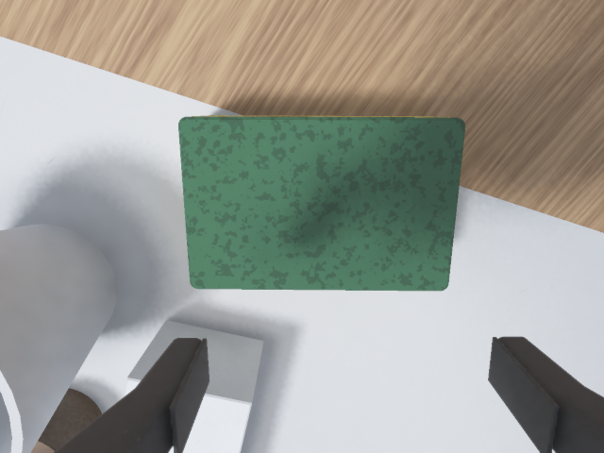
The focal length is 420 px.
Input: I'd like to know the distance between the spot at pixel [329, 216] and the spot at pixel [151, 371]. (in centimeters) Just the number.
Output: 8.4
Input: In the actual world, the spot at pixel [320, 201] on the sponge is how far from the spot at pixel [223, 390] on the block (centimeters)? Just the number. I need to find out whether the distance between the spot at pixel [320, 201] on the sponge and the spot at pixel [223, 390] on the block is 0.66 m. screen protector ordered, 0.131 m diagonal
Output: 8.6
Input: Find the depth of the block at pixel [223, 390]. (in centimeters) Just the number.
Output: 16.7
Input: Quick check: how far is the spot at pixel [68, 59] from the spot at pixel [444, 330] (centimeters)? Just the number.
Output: 21
